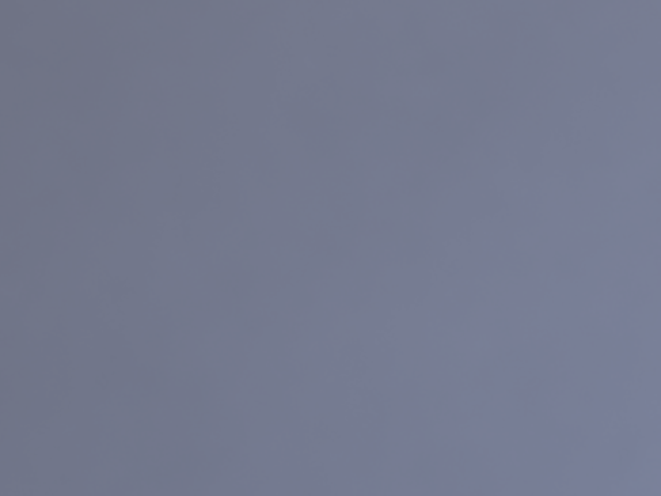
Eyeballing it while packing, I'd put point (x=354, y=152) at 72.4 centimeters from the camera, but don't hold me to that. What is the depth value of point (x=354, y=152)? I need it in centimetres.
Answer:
~99.4 centimeters
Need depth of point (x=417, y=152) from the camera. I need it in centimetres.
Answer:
~99.4 centimeters
